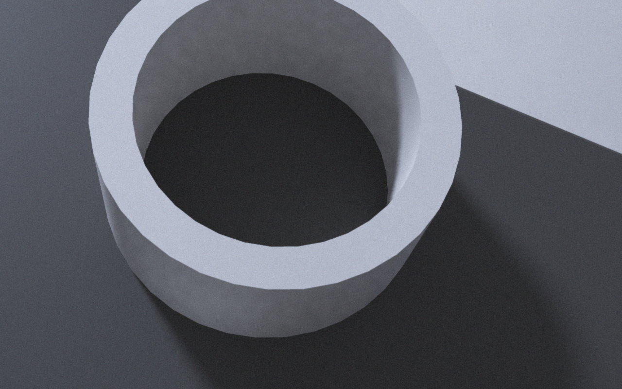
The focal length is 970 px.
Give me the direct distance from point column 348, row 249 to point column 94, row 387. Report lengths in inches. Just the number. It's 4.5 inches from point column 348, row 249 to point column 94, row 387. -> 4.5
